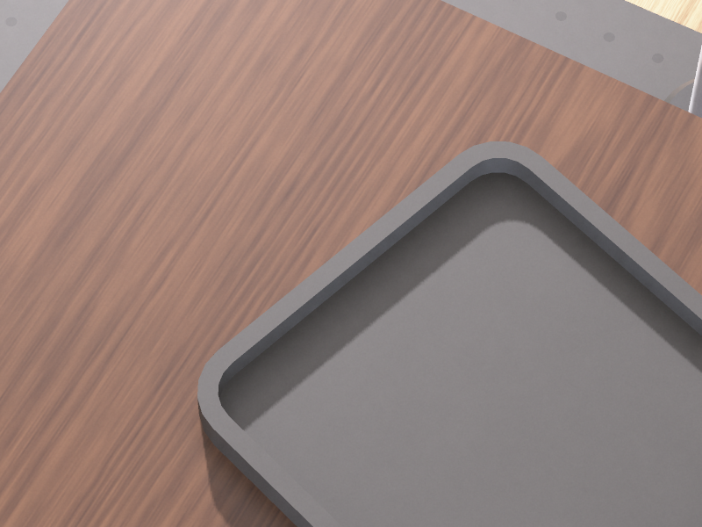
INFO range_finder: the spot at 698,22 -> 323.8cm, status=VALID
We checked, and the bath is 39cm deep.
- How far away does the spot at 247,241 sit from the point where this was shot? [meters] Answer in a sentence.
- The distance between the lens and the spot at 247,241 is 1.136 m.
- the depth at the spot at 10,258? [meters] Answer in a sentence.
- The range from the camera to the spot at 10,258 is 1.132 m.
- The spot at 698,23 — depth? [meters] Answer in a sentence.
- The spot at 698,23 is at a depth of 3.237 m.
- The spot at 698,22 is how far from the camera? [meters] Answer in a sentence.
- The spot at 698,22 sits 3.238 m from the camera.
